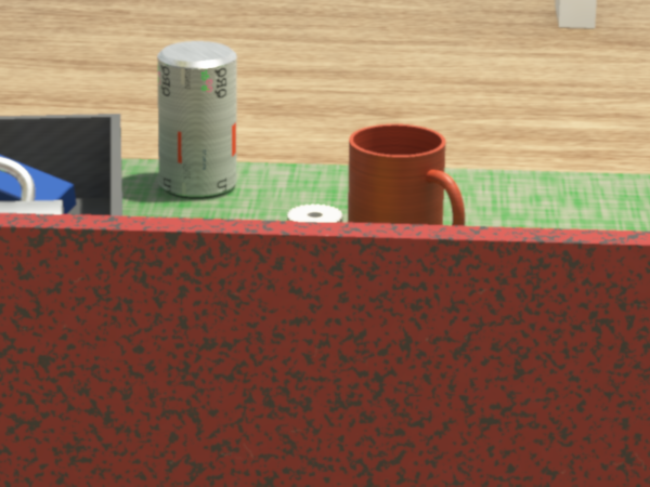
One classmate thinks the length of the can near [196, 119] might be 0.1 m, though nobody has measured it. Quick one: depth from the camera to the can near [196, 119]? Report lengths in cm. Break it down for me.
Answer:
Real size: about 13.2 cm
Opposite edges: (197, 41), (197, 198)
Size in pixels = 198 - 41 = 157 px
Focal length: about 2030 px
Depth = focal length * real size / size in pixels = 2030 * 13.2 / 157 = 170.7 cm
